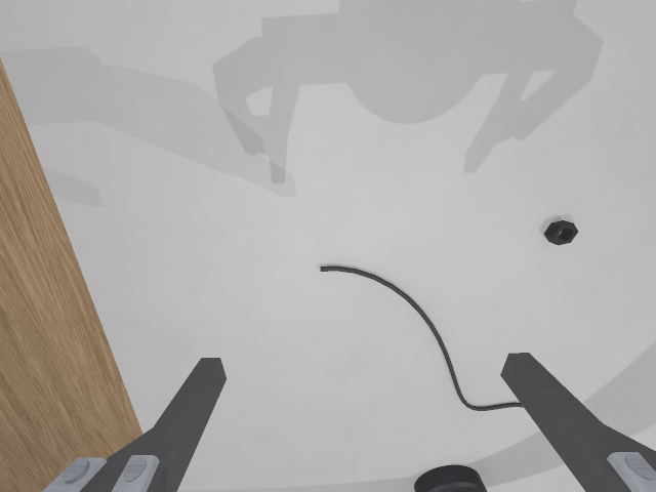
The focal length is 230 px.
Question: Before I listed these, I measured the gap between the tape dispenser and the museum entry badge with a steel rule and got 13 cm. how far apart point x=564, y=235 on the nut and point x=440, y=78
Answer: 15.4 cm.

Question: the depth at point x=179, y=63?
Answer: 14 cm.

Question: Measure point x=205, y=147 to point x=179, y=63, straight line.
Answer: 4.7 cm.

